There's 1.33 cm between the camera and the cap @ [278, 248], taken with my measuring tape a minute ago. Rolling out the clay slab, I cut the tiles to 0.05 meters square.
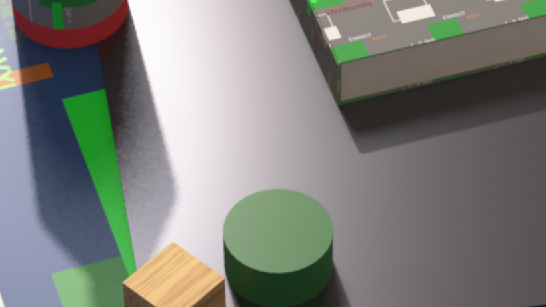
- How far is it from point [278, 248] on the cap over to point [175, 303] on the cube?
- roughly 0.07 meters
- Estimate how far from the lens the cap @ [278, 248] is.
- Roughly 1.33 meters. The 1.33 cm figure must have the wrong number or unit.
